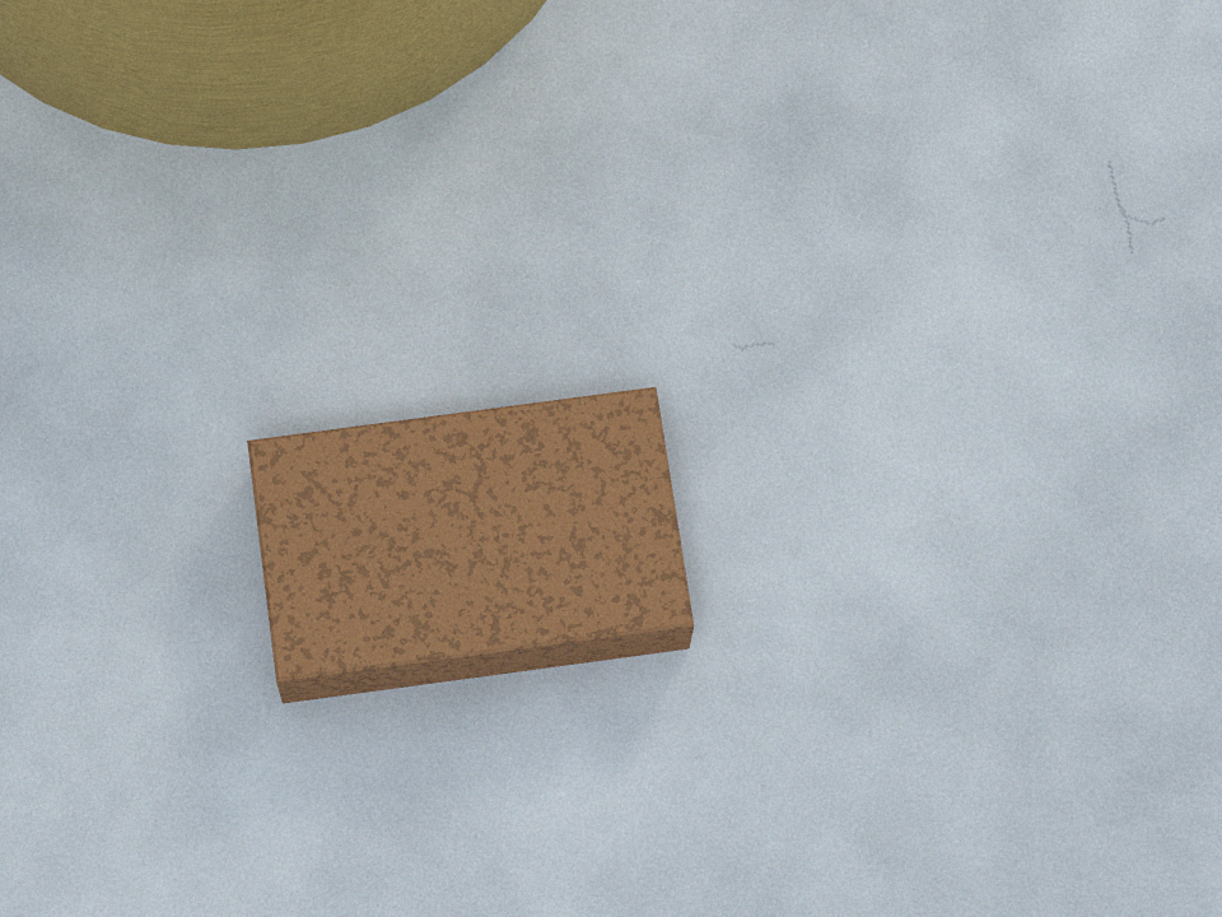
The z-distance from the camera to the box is 80.7cm.
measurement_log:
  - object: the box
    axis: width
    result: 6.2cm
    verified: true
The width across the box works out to 6.2cm.
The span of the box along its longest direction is 9.7cm.
